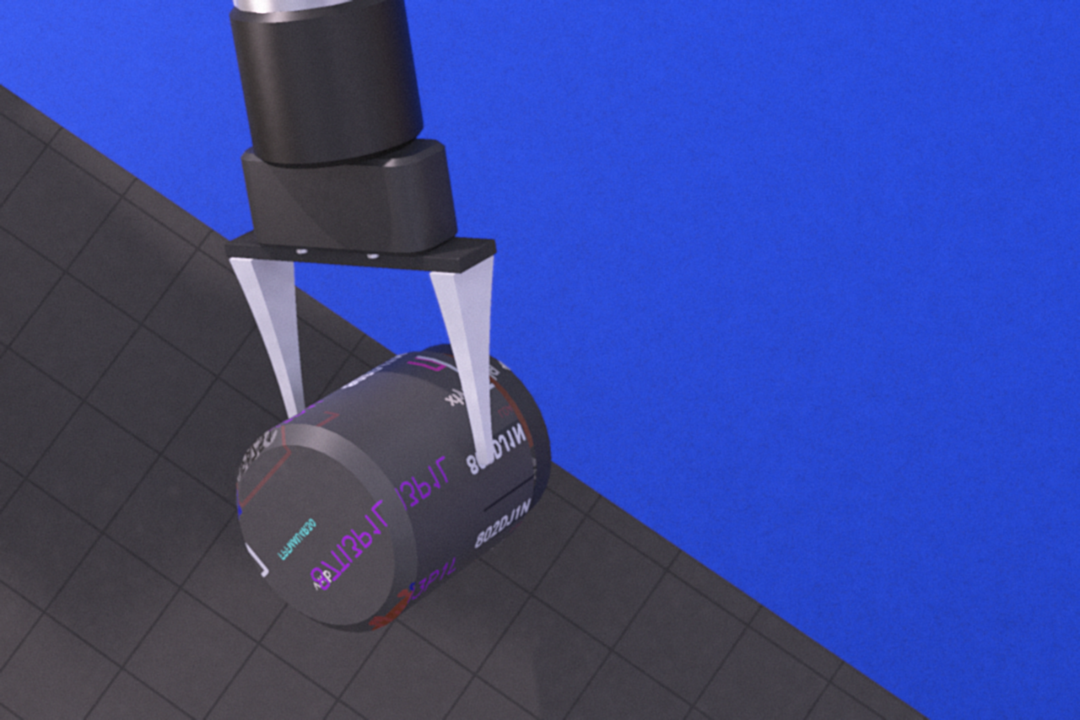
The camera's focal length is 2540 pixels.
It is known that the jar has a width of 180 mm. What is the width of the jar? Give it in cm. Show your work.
Actual span ≈ 18.0 cm (given)
No estimate is needed, so the answer is 18.0 cm.
